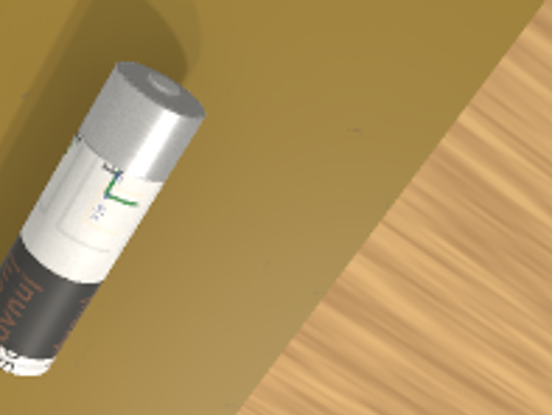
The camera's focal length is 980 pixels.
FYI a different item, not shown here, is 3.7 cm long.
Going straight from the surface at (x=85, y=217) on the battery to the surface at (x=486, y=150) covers 9 cm.
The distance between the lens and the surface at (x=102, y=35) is 20 cm.
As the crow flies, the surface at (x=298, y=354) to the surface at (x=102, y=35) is 9.2 cm.
